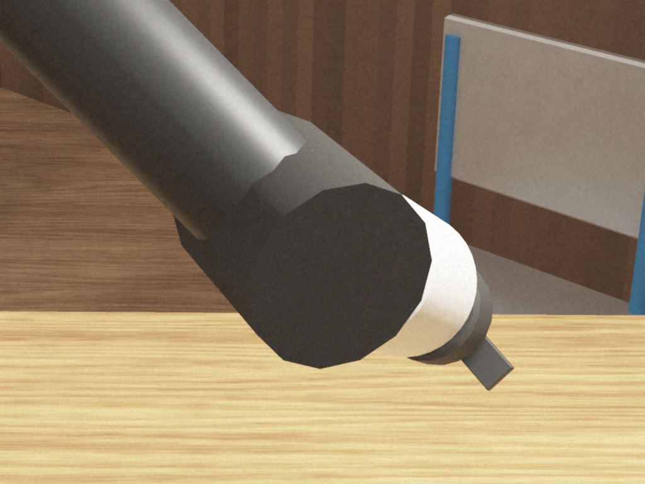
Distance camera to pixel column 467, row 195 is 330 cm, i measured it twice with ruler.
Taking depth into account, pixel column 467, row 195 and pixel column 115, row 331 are 220 cm apart.
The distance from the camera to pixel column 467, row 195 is 330 cm.
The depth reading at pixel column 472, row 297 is 67 cm.
